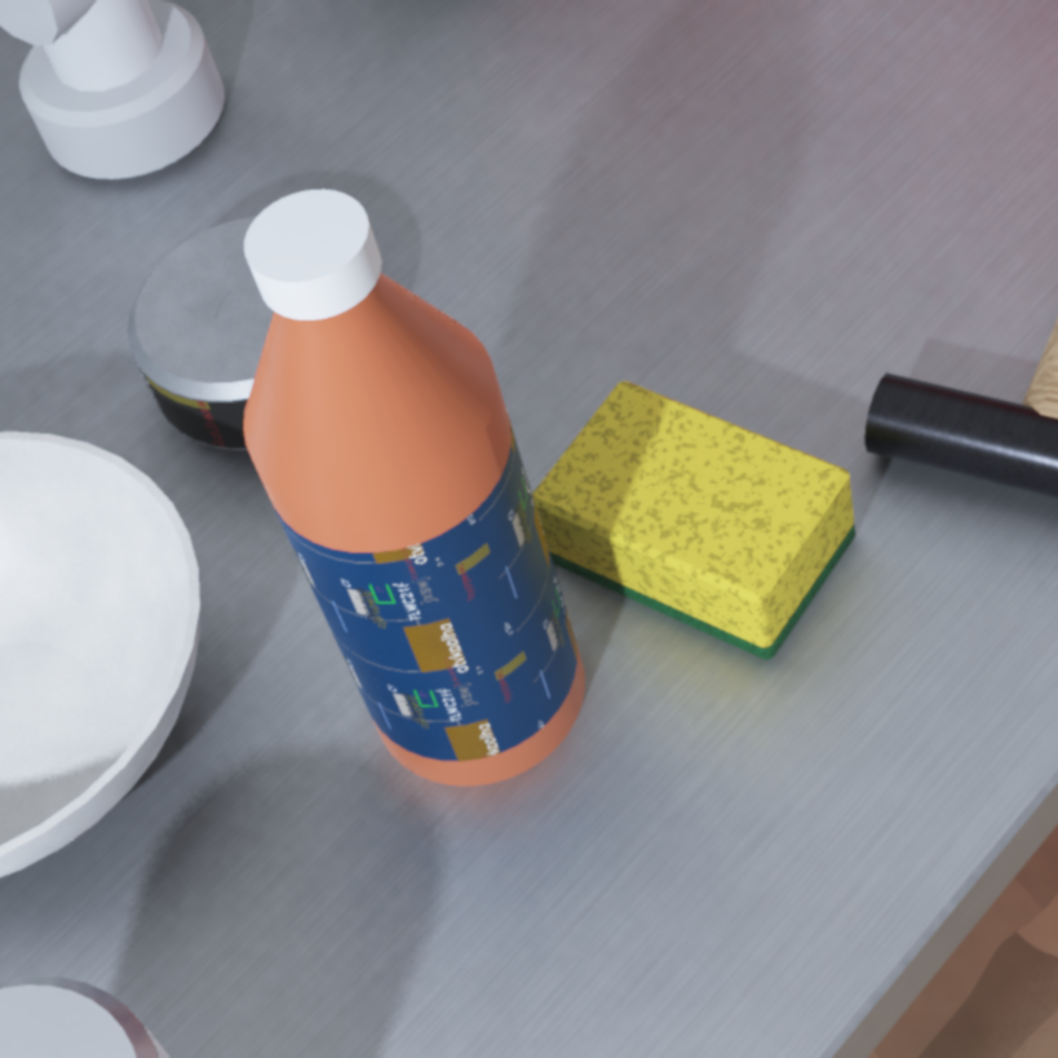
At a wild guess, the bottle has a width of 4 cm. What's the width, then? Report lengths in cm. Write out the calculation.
Distance: about 56.1 cm
Endpoints: (289, 537), (513, 435)
Size in the image = sqrt((513 - 289)^2 + (537 - 435)^2) = 246 px
Focal length: about 2140 px
Actual size = distance * size in the image / focal length = 56.1 * 246 / 2140 = 6.4 cm
